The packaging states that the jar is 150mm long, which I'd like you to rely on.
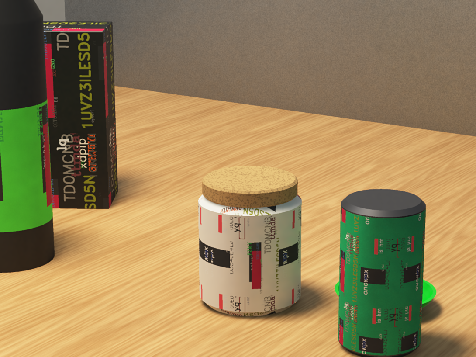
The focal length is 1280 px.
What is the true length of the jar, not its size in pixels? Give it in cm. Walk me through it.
Real size ≈ 15.0 cm, as given
There's nothing to calculate: the length is 15.0 cm.
